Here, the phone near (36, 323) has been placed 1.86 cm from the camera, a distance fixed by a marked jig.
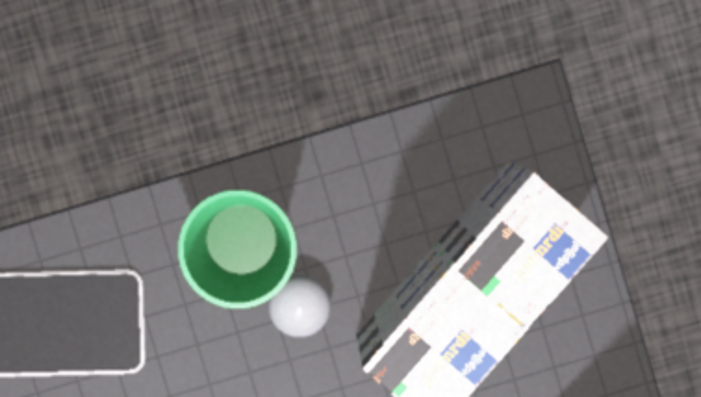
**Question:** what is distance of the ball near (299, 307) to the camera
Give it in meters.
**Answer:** Somewhere near 1.82 meters.

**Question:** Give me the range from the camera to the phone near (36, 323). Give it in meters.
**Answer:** Roughly 1.86 meters. The 1.86 cm figure must have the wrong number or unit.

